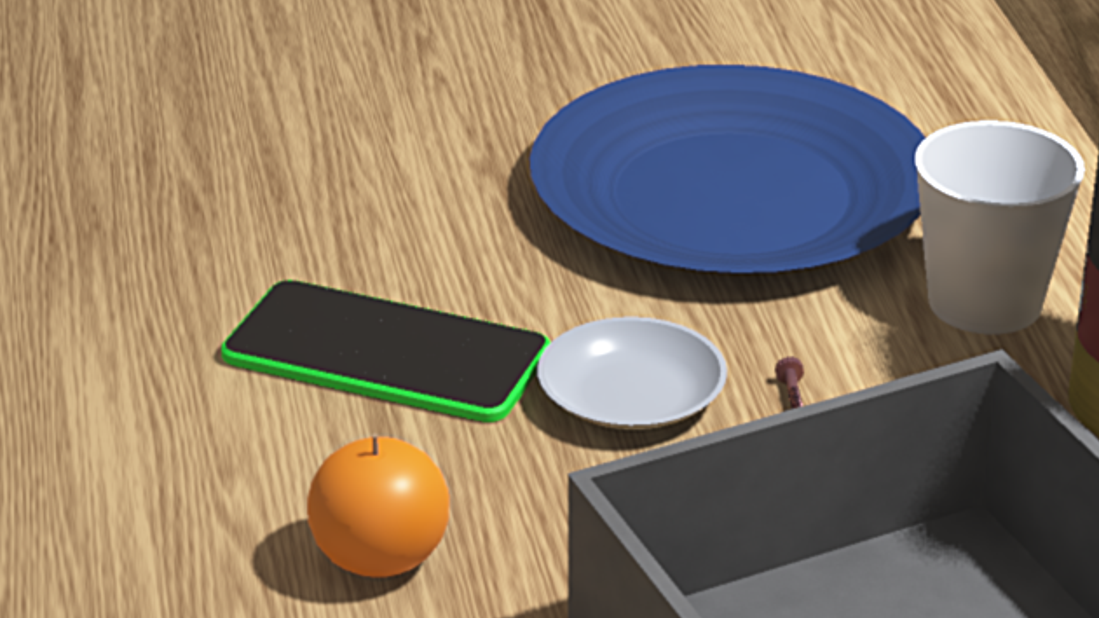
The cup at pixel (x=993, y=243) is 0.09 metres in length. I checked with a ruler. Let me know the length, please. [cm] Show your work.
True span = 9.0 cm (your figure)
So the length is 9.0 cm.
